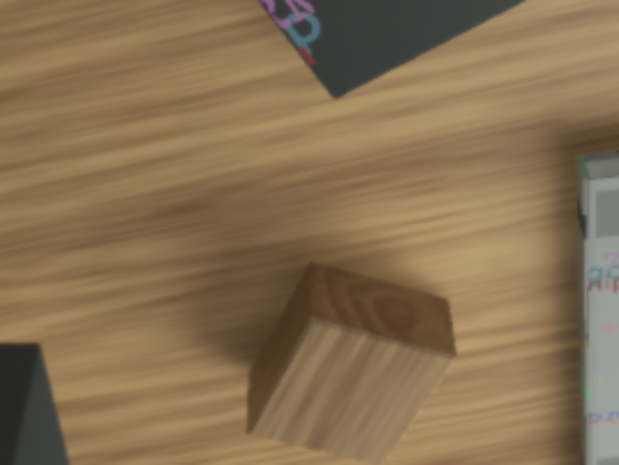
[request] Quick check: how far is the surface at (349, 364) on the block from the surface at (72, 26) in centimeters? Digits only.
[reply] 13
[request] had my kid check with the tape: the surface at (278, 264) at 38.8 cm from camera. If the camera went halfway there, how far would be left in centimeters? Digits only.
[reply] 19.4
